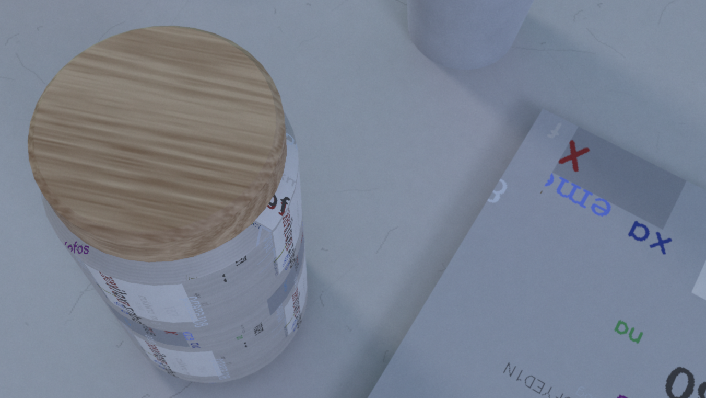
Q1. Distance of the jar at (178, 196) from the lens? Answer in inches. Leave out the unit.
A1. 7.5

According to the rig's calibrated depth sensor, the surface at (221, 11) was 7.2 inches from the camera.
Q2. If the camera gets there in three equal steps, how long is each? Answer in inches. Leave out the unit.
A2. 2.4

